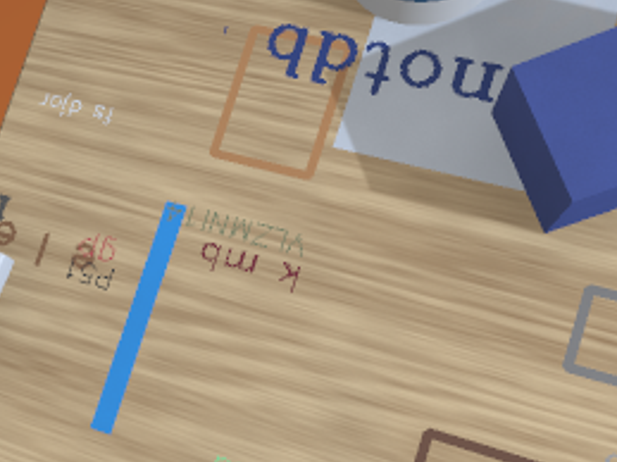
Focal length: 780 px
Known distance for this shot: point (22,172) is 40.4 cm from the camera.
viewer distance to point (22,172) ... 40.4 cm
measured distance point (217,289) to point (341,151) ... 9 cm
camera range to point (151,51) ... 42.1 cm
